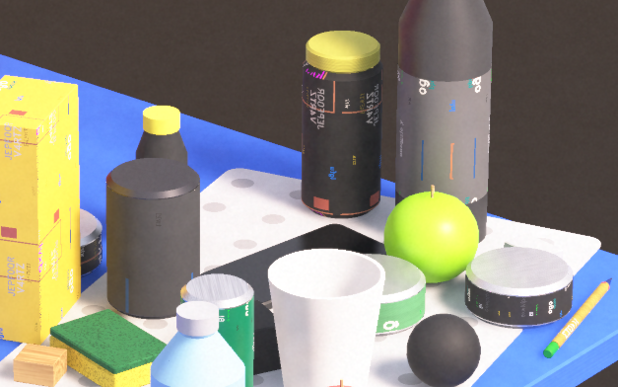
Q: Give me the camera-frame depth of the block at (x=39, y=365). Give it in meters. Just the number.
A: 3
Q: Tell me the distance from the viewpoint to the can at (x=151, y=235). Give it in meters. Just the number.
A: 3.1
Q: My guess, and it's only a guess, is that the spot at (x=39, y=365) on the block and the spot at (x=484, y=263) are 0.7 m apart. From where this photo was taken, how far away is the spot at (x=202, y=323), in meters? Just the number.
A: 2.8
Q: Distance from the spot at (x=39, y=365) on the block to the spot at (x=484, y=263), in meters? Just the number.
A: 0.4
